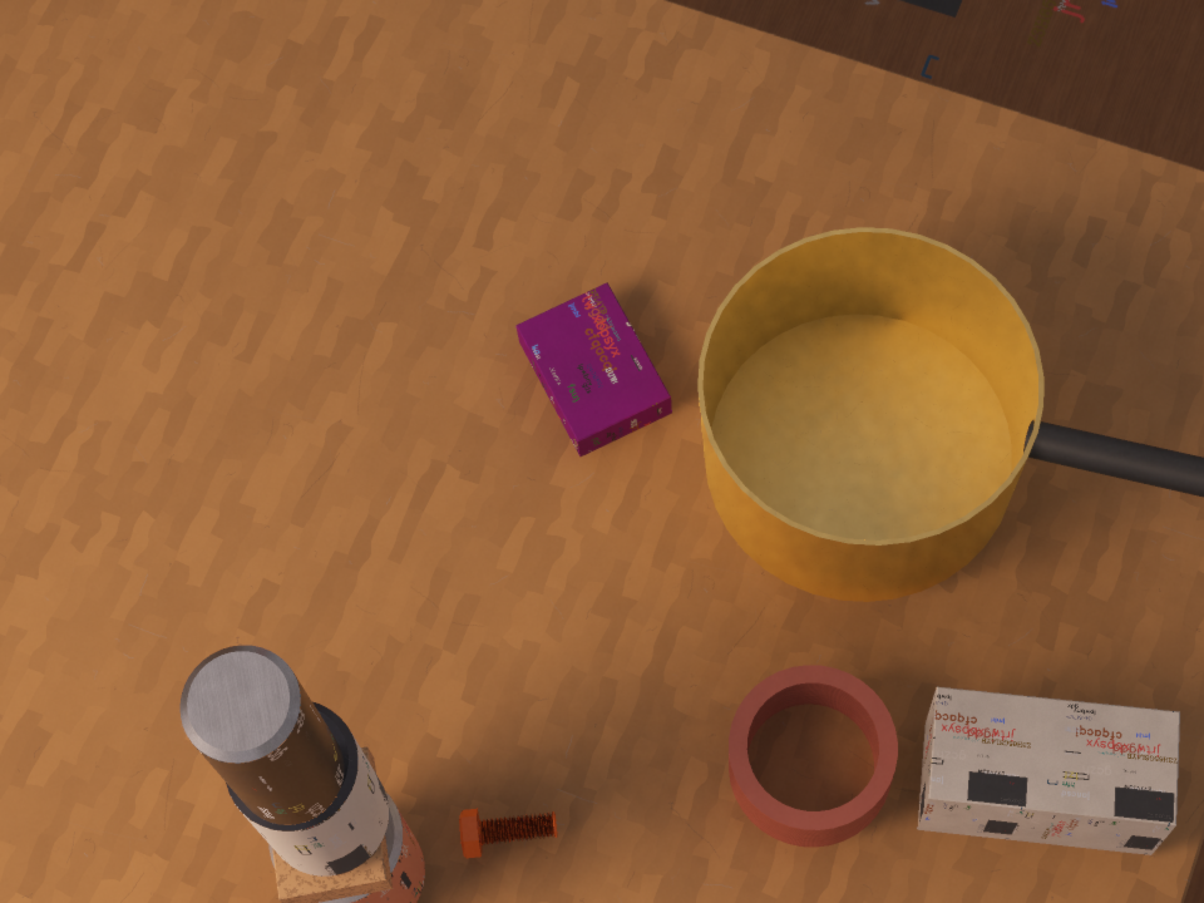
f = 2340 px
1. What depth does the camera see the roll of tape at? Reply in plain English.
The camera sees the roll of tape at a depth of 138.1 cm.
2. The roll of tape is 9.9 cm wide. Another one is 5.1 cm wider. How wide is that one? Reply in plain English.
That would be 15 cm.
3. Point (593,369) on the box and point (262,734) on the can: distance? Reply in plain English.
Straight-line distance, point (593,369) on the box to point (262,734) on the can: 51.8 cm.
